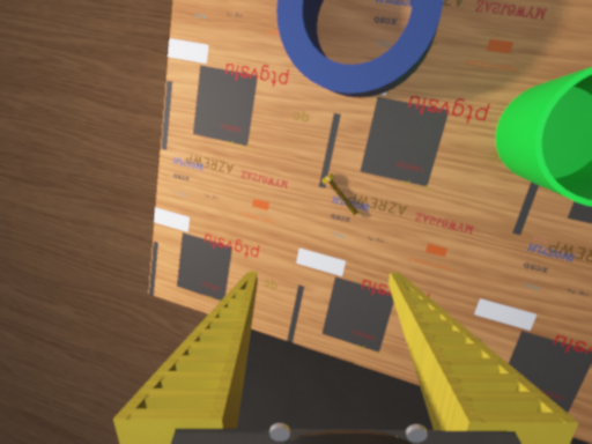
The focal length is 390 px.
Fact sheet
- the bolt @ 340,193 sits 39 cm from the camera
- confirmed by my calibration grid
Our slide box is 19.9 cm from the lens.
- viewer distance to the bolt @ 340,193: 39 cm
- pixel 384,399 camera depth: 74.4 cm
